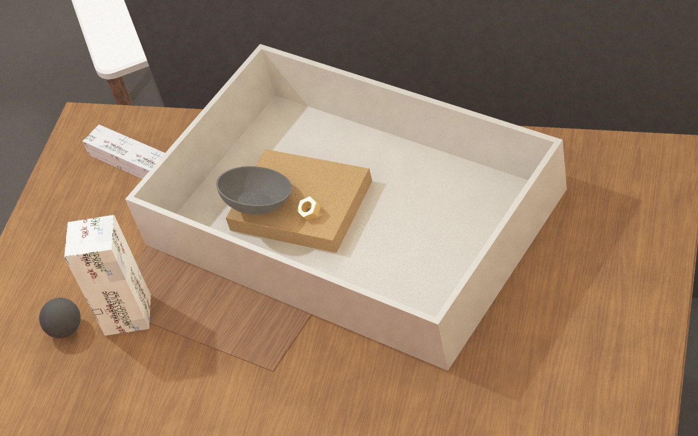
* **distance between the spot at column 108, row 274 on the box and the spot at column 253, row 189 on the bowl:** 0.3 meters
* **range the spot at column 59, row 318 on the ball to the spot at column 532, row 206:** 0.8 meters
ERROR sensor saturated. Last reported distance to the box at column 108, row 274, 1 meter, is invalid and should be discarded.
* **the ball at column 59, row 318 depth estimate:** 2.3 meters
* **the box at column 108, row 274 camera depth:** 2.2 meters
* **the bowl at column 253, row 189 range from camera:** 2.4 meters
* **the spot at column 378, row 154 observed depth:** 2.5 meters
